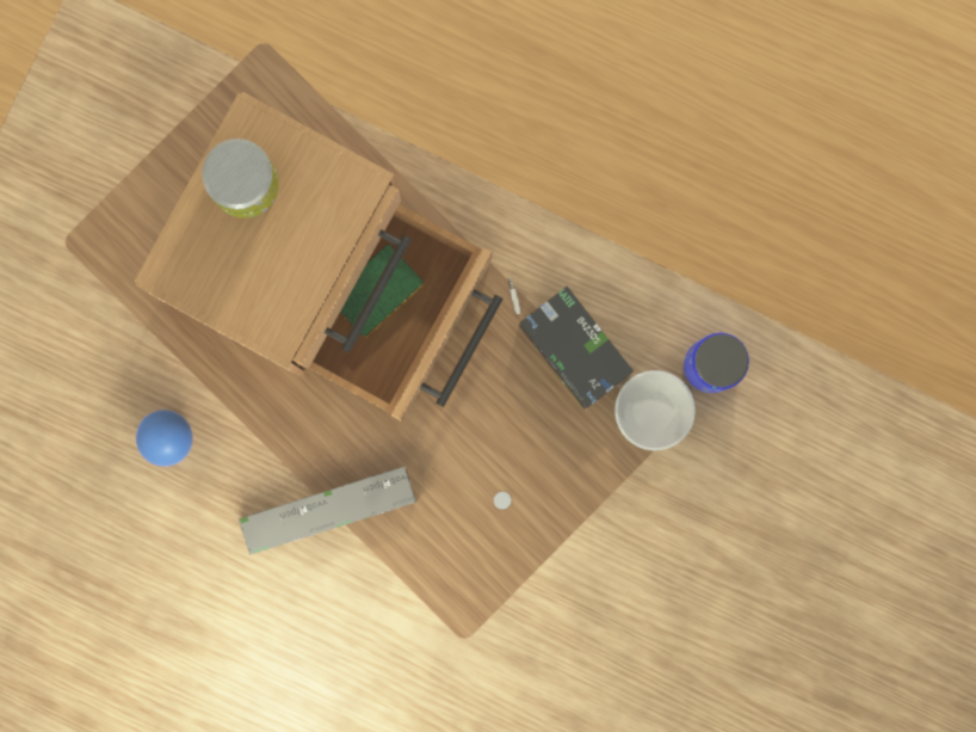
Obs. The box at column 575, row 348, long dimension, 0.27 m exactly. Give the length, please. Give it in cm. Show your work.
Real size = 27.0 cm, as given
Answer: 27.0 cm
